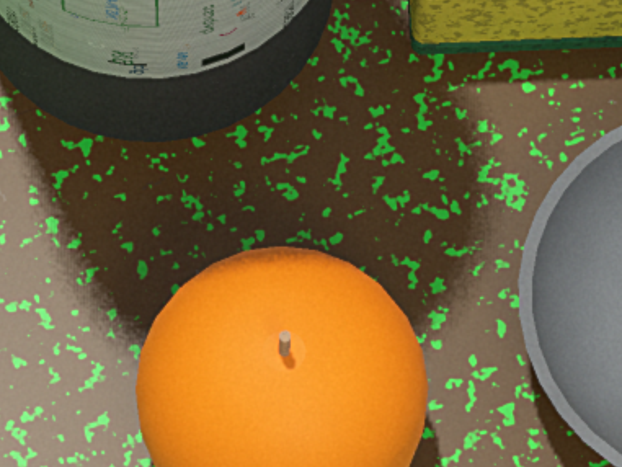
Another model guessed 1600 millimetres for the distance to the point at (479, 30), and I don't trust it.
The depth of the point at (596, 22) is 897 millimetres.
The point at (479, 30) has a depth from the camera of 898 millimetres.
